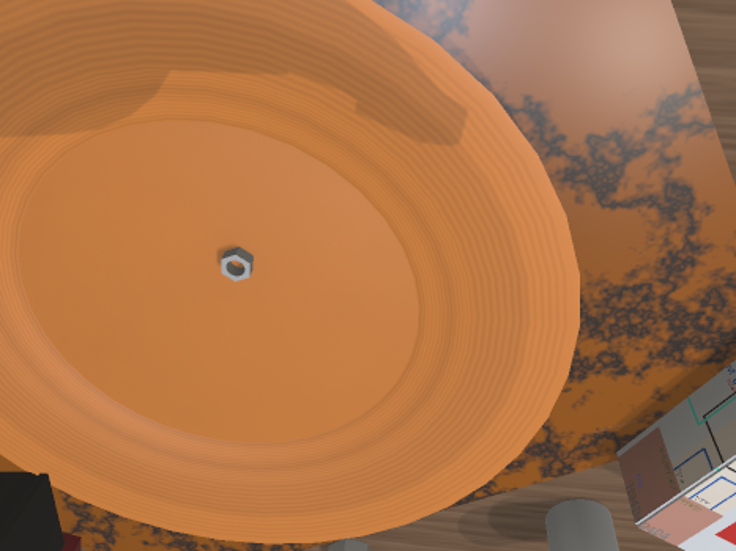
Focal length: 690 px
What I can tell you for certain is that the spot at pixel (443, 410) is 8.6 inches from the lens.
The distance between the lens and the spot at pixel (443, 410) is 8.6 inches.
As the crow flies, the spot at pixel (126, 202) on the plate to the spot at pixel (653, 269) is 5.8 inches.
